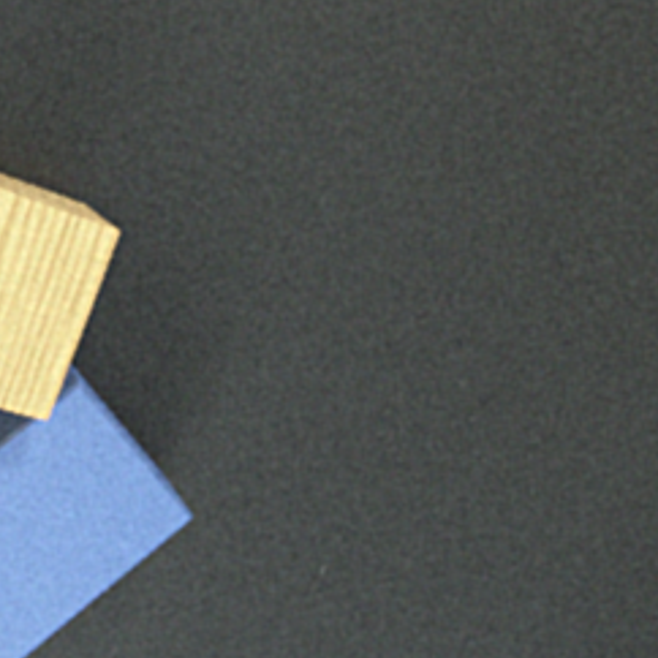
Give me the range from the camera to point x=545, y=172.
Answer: 45.5 cm.
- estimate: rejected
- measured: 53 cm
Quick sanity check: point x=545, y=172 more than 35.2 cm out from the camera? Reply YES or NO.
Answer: YES.
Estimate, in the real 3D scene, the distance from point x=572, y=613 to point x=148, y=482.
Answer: 25.9 cm.
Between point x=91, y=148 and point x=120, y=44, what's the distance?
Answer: 4.1 cm.
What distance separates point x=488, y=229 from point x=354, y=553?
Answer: 15.8 cm.
